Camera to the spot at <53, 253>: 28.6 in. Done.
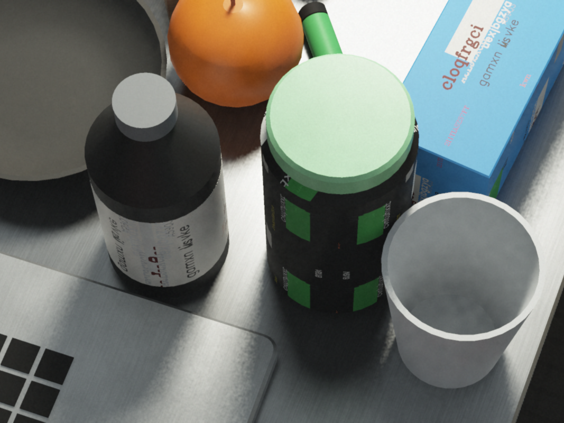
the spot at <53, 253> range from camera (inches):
28.6
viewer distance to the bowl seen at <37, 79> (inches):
30
